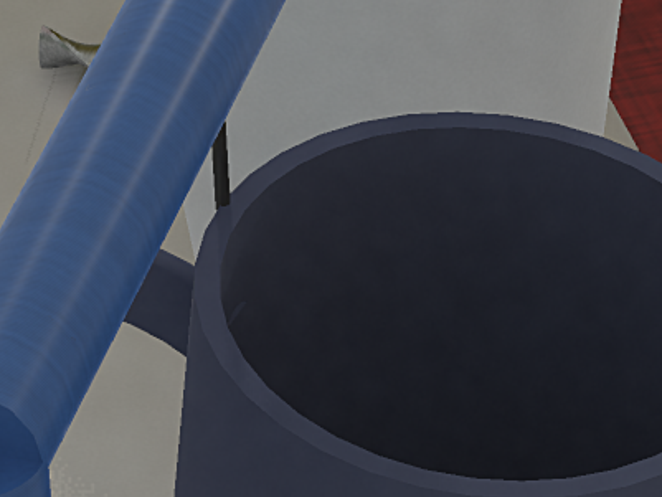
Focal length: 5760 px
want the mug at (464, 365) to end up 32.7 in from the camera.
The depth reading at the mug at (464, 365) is 28.6 in.
